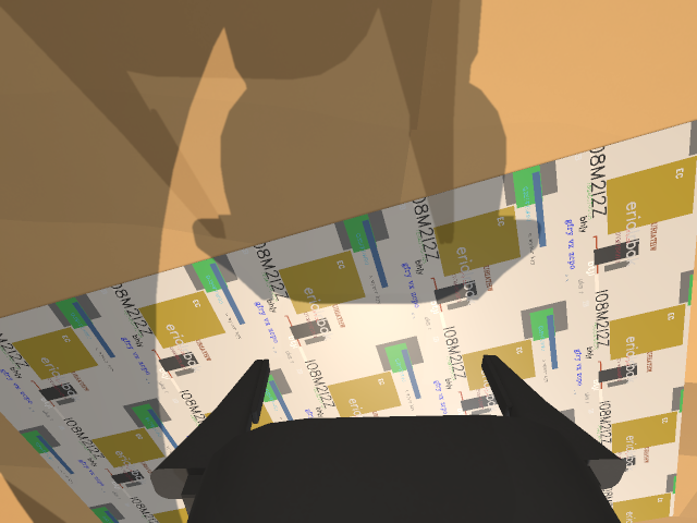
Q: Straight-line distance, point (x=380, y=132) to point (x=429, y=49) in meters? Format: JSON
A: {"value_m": 0.027}
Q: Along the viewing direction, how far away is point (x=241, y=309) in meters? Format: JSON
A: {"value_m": 0.157}
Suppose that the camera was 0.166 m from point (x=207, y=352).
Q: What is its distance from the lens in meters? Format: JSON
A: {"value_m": 0.166}
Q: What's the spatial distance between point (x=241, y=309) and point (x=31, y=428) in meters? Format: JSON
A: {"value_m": 0.125}
